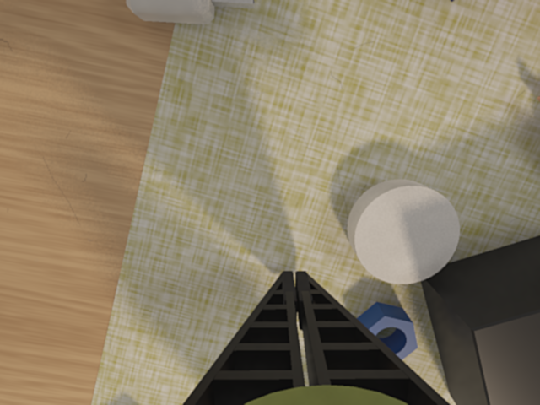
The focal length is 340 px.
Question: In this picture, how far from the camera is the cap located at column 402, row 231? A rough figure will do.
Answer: 15 cm

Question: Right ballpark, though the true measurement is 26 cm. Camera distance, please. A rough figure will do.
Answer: 26 cm

